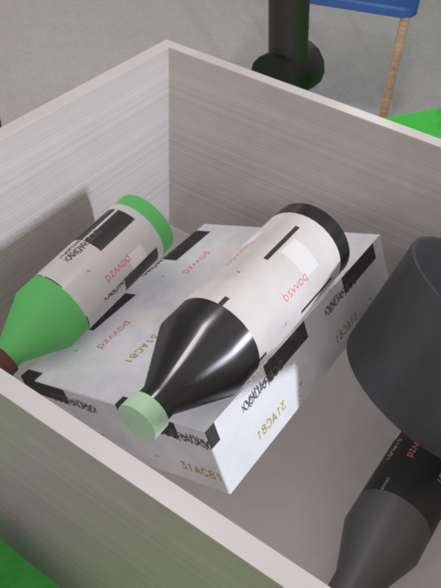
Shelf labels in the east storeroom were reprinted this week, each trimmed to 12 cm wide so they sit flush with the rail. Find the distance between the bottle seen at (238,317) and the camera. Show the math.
Actual span ≈ 6.6 cm
Opposite edges: (197, 289), (266, 358)
Span in pixels = √((266 - 197)² + (358 - 289)²) = 98 px
Focal length ≈ 720 px
Distance from the camera = focal length · actual span / span in pixels = 720 · 6.6 / 98 = 48.5 cm
